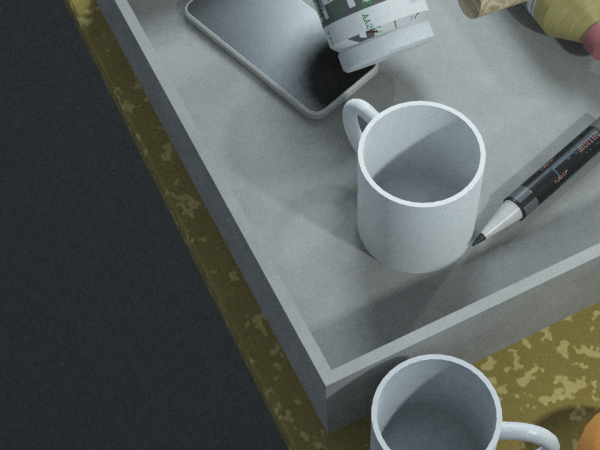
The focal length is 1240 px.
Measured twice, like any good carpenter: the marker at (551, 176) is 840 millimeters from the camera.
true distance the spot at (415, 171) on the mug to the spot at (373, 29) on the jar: 102 millimeters
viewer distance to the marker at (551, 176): 840 millimeters
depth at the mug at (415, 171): 860 millimeters
